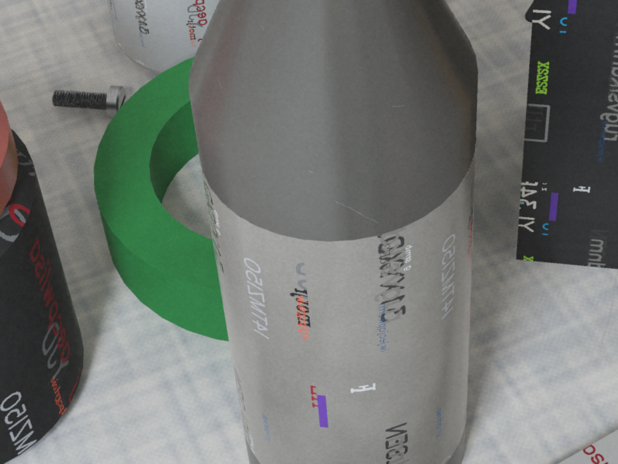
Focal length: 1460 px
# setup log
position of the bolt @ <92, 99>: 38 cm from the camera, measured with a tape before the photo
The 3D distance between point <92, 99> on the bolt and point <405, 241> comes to 16.7 cm.
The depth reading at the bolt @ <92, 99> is 38 cm.
